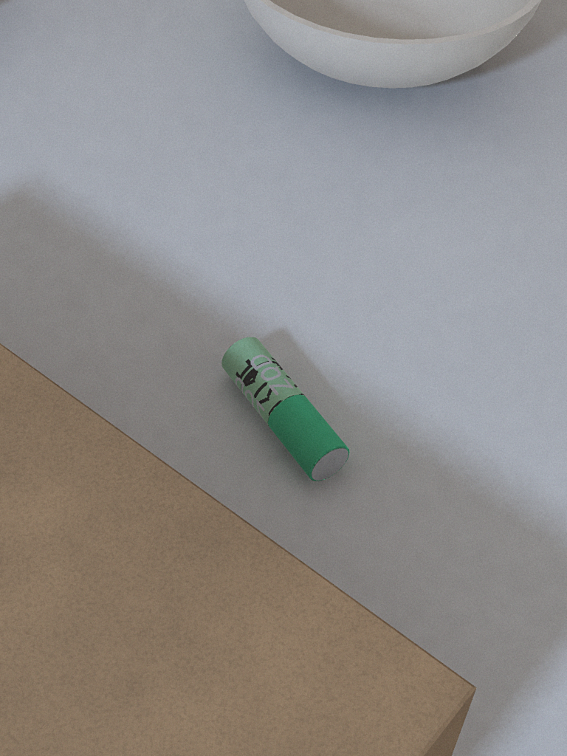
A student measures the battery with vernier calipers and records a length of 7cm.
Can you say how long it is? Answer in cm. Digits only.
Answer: 7
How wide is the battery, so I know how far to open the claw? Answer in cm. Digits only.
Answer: 1.9
